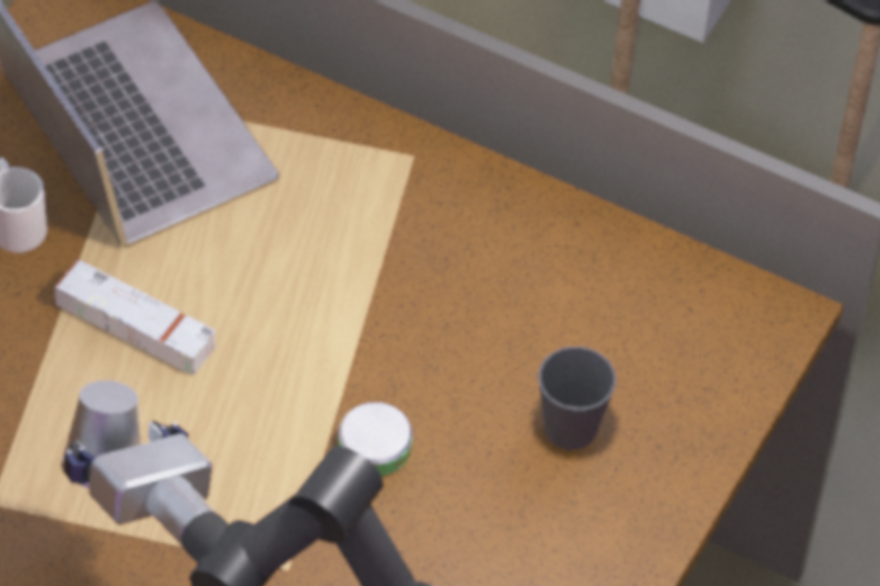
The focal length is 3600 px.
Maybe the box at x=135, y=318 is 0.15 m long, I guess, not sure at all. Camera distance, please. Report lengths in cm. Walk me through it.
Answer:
Actual span ≈ 20.2 cm
Edges: (61, 279), (208, 355)
Apparent span = √((208 − 61)² + (355 − 279)²) = 165 px
Depth = focal length × actual span ÷ apparent span = 3600 × 20.2 ÷ 165 = 440.7 cm
